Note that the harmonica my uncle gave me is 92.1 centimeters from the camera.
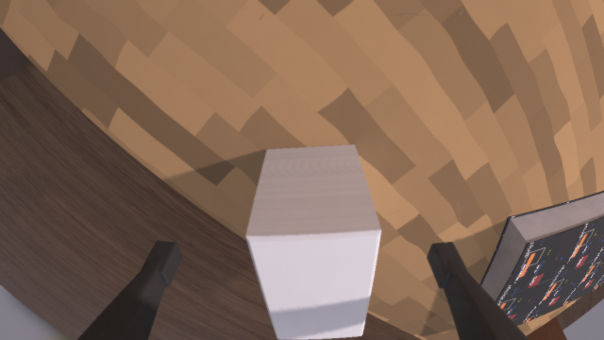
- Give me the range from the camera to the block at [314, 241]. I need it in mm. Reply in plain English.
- The block at [314, 241] sits 83 mm from the camera.
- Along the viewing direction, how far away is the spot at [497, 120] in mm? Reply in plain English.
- The scene depth at the spot at [497, 120] is 122 mm.
